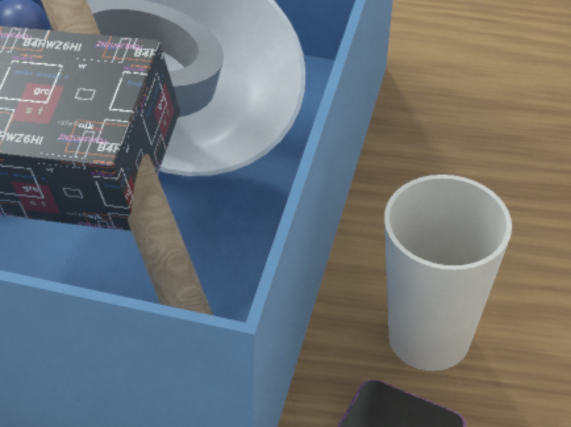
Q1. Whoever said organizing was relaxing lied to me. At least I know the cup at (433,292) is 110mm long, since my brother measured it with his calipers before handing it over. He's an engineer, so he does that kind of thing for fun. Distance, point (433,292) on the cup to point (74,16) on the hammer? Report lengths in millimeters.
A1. 233

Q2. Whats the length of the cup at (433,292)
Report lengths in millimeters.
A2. 110

